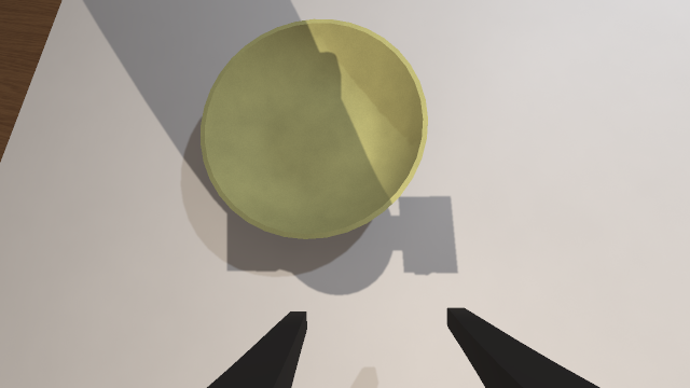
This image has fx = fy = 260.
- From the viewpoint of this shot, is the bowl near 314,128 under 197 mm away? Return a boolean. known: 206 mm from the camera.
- False
